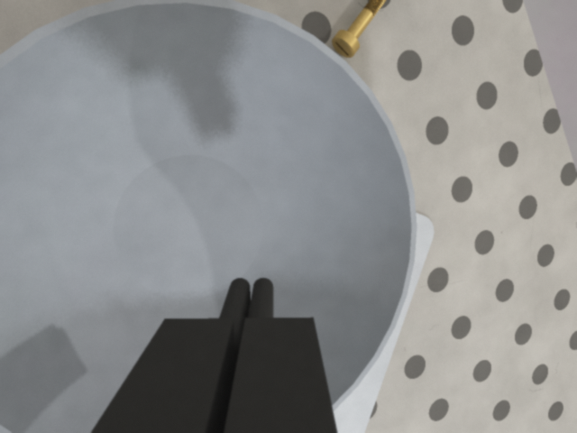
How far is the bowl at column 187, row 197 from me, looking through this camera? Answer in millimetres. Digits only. 218
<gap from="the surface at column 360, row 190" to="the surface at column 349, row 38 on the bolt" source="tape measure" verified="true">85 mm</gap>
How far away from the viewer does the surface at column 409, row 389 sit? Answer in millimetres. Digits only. 299
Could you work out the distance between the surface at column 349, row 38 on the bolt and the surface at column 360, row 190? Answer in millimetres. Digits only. 85
